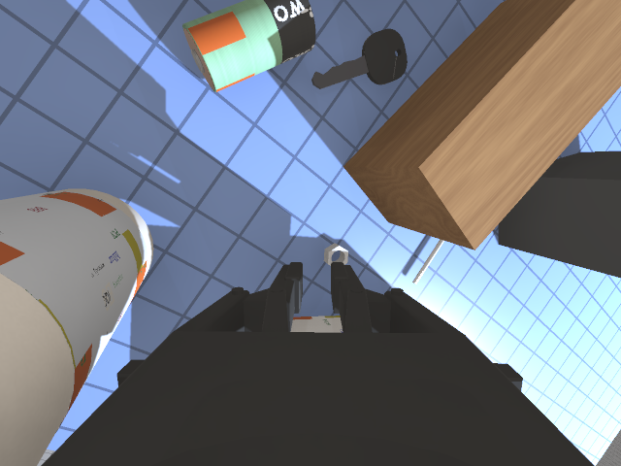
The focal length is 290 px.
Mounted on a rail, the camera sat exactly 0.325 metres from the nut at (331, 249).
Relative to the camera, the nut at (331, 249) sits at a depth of 0.325 metres.
